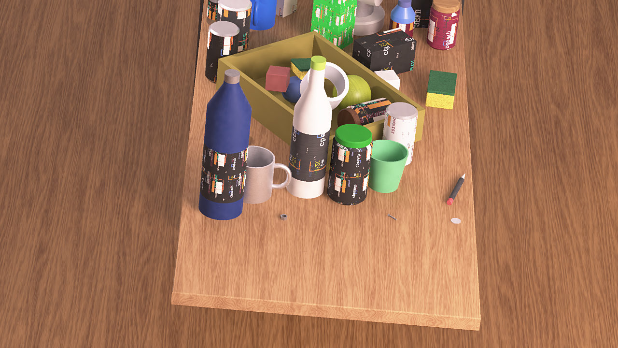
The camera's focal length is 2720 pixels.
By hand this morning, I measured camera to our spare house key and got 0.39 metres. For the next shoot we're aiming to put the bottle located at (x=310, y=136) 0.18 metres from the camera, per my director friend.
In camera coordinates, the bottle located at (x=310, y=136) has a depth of 5.4 metres.
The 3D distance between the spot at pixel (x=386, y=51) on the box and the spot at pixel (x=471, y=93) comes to 1.52 metres.
